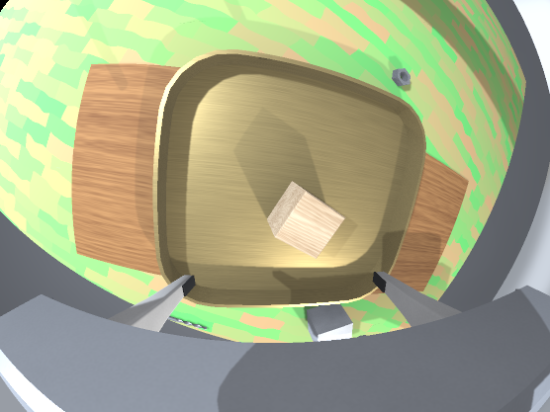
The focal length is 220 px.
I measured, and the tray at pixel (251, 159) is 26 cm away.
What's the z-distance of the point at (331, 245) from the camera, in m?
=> That's 0.316 metres.
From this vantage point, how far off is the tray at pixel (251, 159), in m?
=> The camera is 0.26 metres from the tray at pixel (251, 159).
